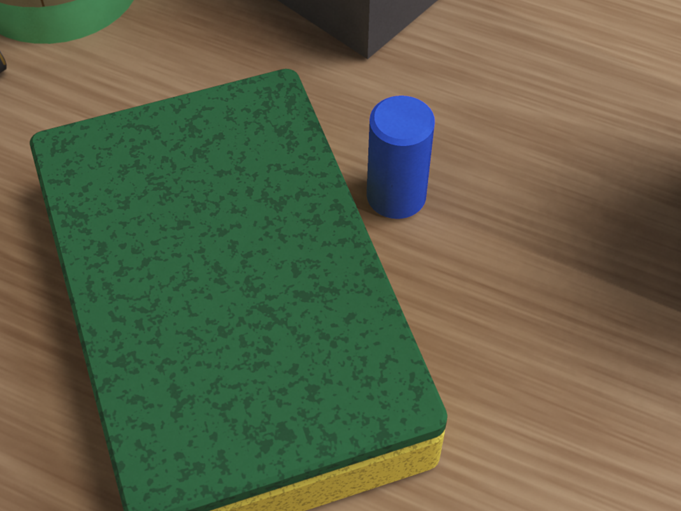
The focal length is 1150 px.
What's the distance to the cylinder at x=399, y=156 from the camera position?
28cm.
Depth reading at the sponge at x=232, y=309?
26cm.
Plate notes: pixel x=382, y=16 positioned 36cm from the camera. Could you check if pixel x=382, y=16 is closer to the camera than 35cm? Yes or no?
No.
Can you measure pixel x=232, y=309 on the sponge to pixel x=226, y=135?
6cm.
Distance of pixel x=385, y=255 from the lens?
33cm.
